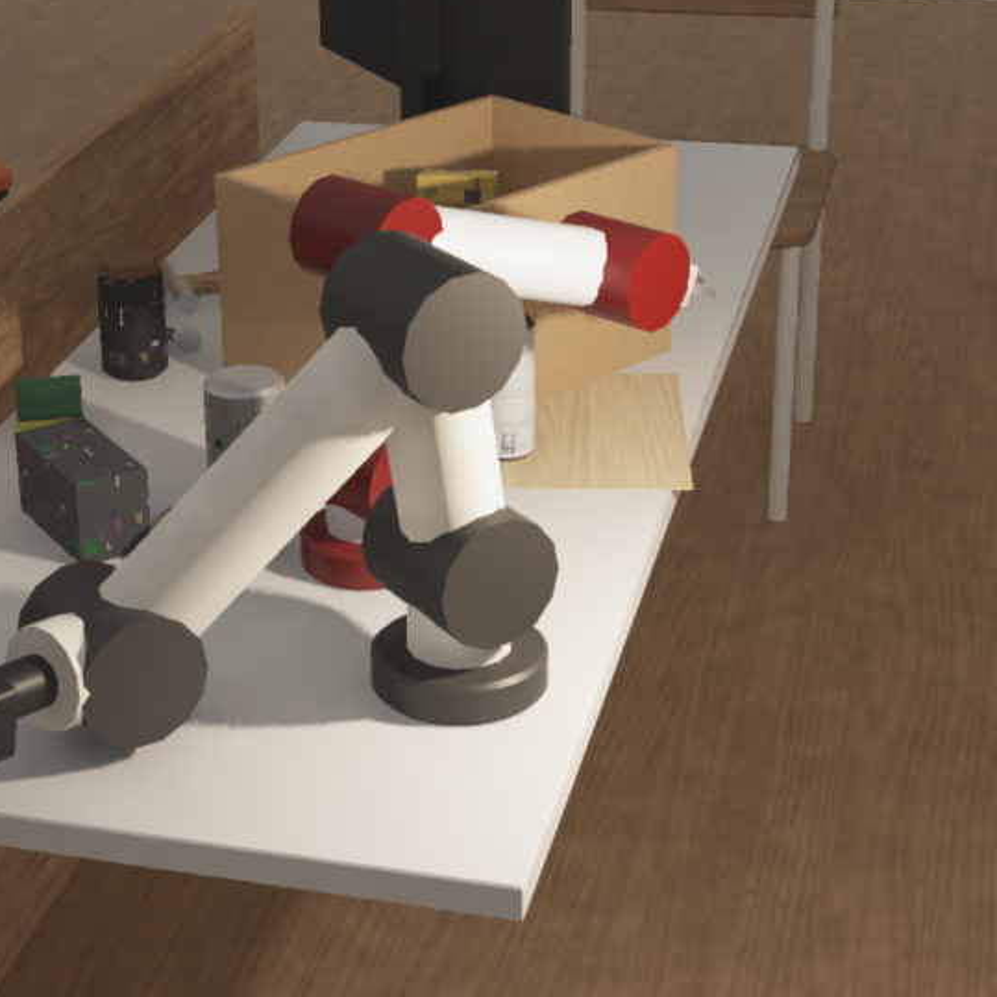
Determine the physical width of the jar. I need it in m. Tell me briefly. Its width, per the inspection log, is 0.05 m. The jar has a width of 0.05 m.
